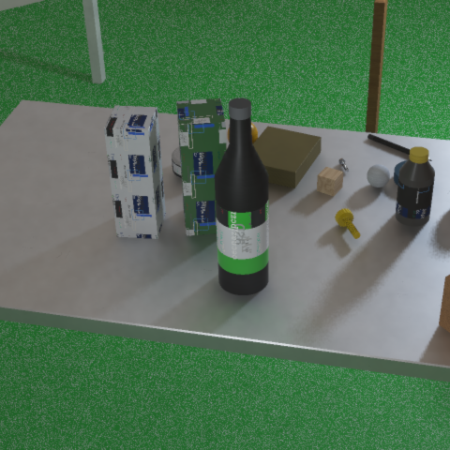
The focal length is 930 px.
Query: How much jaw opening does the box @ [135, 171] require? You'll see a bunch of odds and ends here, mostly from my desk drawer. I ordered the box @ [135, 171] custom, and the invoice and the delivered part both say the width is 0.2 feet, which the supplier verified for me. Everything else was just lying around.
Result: 0.2 feet
